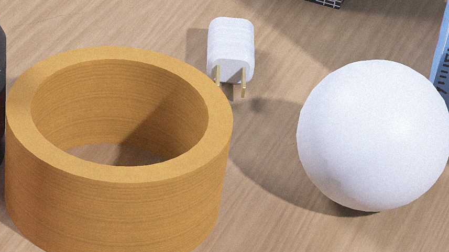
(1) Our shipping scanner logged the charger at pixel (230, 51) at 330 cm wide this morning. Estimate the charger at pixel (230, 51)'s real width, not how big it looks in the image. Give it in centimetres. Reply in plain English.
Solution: I think there's been a mix-up: it looks like 2.3 cm, not 330 cm.
